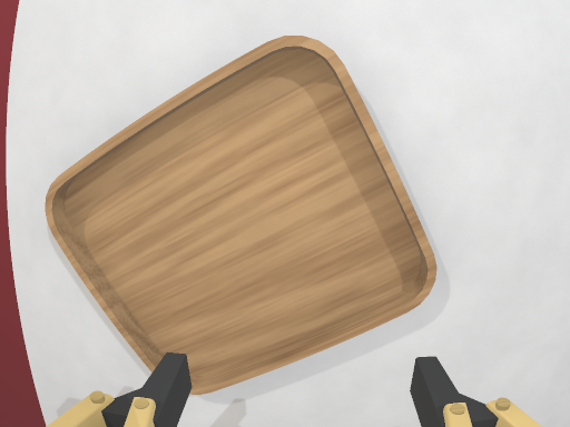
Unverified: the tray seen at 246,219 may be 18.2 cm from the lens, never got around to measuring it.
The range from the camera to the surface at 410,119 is 23 cm.
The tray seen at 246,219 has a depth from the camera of 25.1 cm.
